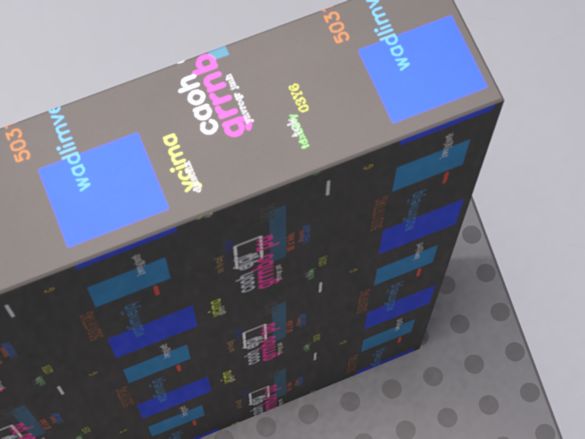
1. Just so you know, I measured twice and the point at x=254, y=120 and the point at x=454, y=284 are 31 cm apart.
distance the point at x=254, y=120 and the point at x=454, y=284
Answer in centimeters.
31
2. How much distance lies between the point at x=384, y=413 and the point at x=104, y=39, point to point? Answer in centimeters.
94.3
